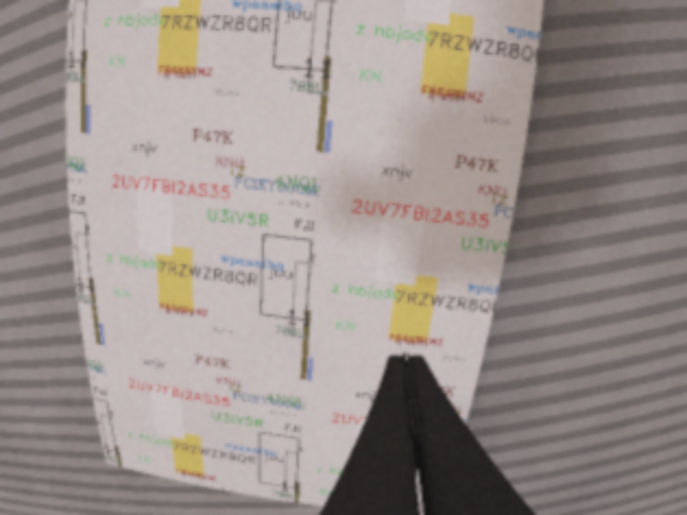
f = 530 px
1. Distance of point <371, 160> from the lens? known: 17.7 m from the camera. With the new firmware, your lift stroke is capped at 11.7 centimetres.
About 17.7 centimetres, going by the photo. Is 17.7 m a typo?
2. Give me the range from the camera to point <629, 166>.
18.5 centimetres
